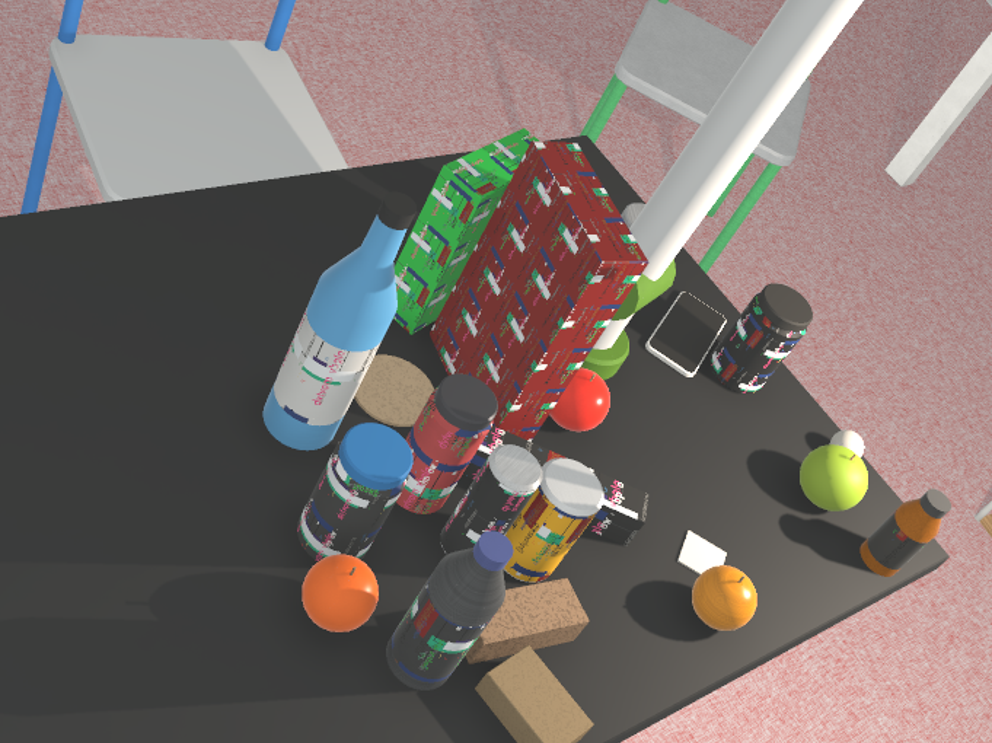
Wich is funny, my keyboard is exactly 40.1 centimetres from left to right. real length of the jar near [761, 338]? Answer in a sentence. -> My estimate is 14.1 centimetres.
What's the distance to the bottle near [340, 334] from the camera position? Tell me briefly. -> Approximately 119.4 centimetres.
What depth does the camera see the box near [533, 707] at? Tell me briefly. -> 116.3 centimetres from the camera.
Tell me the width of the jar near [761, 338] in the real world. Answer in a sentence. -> My estimate is 6.9 centimetres.
